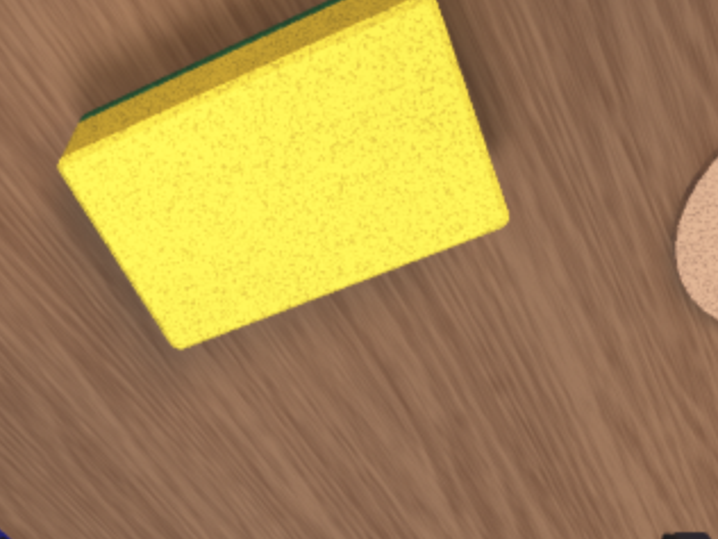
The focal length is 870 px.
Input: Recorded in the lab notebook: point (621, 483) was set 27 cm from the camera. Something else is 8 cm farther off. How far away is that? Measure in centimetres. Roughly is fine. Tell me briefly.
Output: Going by the figure you gave, it's 35 cm.
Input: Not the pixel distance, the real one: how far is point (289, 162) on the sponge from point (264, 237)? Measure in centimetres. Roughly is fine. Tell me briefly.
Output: Straight-line distance, point (289, 162) on the sponge to point (264, 237): 2 cm.
